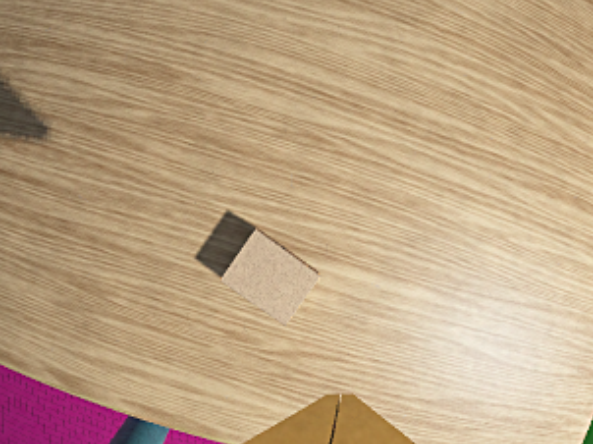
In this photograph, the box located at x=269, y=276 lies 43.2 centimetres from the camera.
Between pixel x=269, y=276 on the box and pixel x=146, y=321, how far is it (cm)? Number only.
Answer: 15.8
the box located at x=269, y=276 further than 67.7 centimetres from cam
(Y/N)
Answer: N
